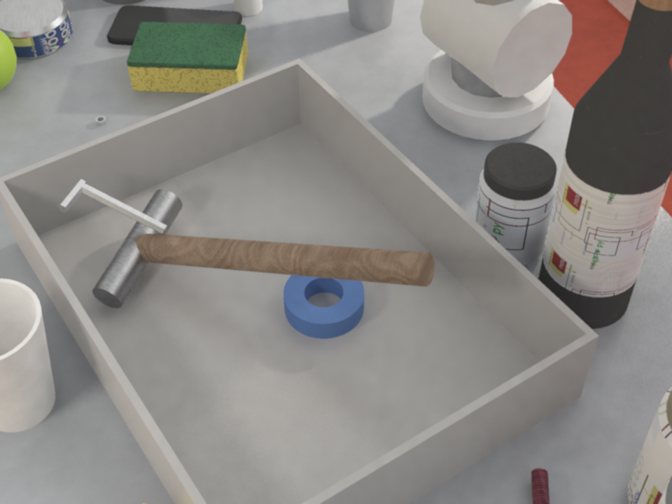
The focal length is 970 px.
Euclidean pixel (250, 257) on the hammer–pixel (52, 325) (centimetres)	18.2
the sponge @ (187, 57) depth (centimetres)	98.7
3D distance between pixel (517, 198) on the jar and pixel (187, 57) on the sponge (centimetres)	39.6
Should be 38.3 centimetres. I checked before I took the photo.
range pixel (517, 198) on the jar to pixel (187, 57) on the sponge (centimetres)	38.3
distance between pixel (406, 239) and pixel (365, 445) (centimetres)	20.5
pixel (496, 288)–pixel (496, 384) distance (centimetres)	7.5
